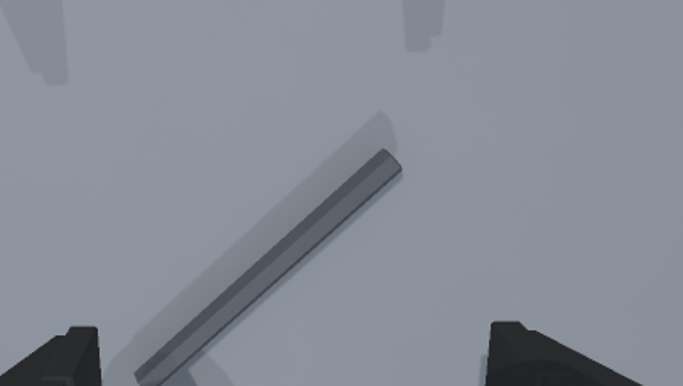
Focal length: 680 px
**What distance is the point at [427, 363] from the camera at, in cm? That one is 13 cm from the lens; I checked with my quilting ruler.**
13 centimetres

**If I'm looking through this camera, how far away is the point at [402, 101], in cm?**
11.9 centimetres

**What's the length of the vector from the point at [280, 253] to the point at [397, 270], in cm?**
2.2 centimetres

